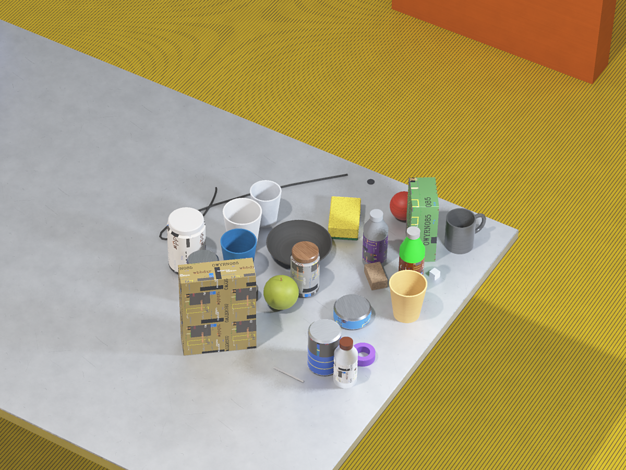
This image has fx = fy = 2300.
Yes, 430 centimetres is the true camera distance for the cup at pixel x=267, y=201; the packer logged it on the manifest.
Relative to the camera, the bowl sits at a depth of 434 centimetres.
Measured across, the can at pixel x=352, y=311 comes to 7 centimetres.
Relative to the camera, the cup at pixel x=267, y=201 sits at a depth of 430 centimetres.
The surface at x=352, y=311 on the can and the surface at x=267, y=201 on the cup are 29 centimetres apart.
